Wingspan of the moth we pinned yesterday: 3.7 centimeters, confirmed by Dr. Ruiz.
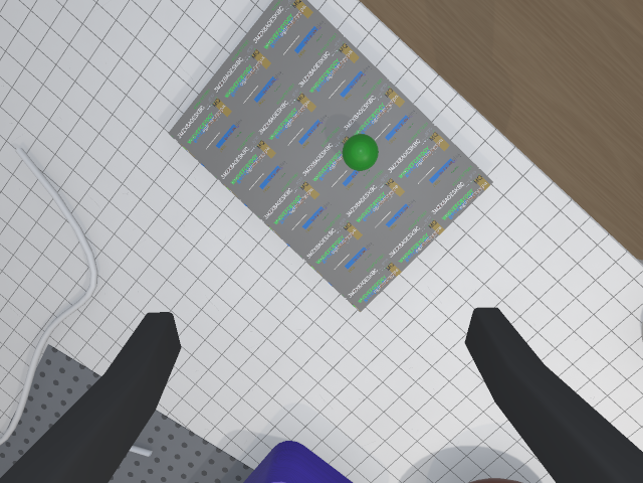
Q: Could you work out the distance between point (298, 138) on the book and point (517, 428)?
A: 26.9 centimeters
